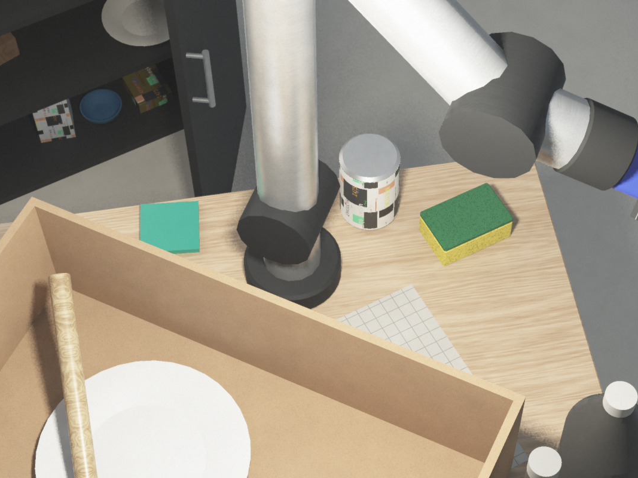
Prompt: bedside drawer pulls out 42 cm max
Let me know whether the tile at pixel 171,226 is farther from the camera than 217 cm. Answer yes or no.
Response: no

